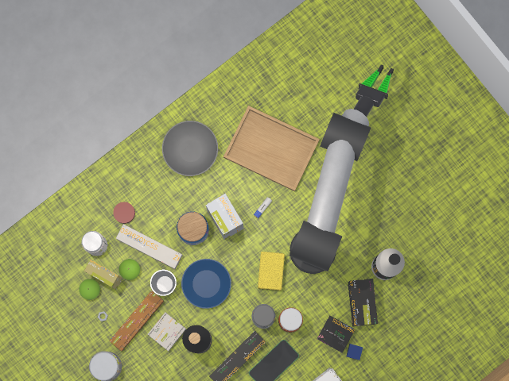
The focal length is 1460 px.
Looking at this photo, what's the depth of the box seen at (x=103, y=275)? The camera is 4.02m from the box seen at (x=103, y=275).
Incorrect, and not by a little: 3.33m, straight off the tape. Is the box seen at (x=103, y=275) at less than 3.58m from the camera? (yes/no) yes
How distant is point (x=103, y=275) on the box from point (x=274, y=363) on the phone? I get 0.46m.
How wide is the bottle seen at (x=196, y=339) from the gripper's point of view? 0.07m wide.
